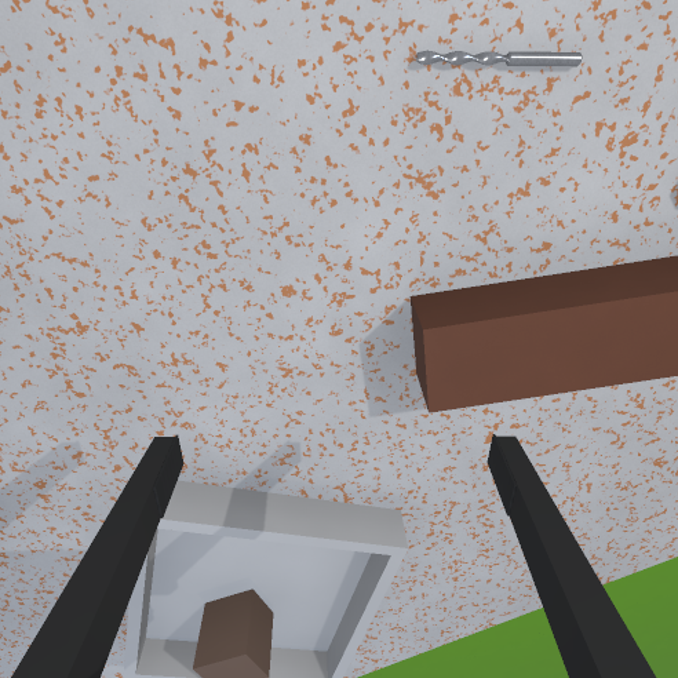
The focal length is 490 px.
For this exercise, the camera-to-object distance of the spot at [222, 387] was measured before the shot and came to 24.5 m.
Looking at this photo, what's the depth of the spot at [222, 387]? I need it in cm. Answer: About 24.5 cm, going by the photo. Is 24.5 m a typo?
